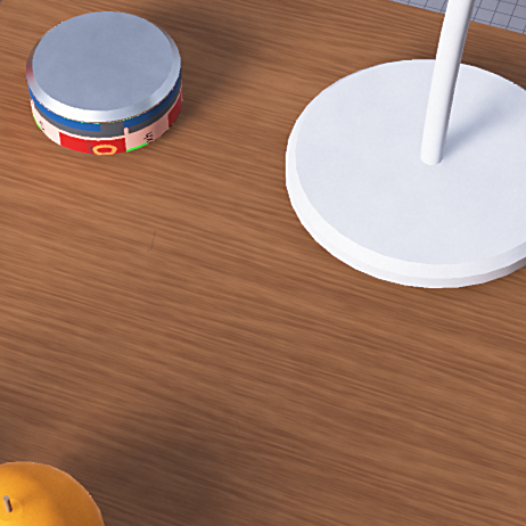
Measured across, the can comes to 3.3 inches.
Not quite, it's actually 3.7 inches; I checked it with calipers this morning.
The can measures 3.7 inches across.
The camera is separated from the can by 36.5 inches.
